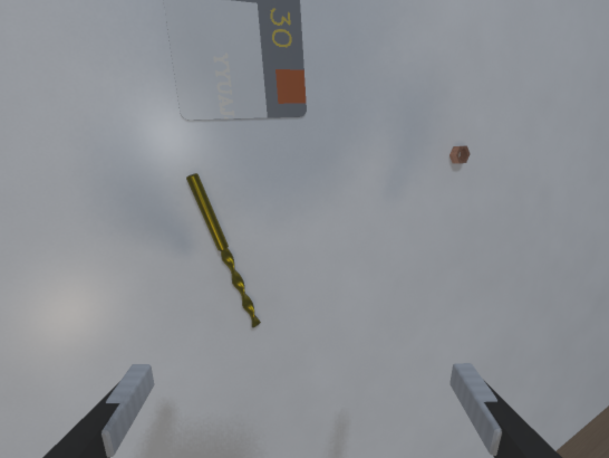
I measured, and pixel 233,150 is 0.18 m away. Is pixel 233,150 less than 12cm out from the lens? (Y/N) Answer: N
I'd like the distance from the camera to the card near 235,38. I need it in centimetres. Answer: That's 16.9cm.
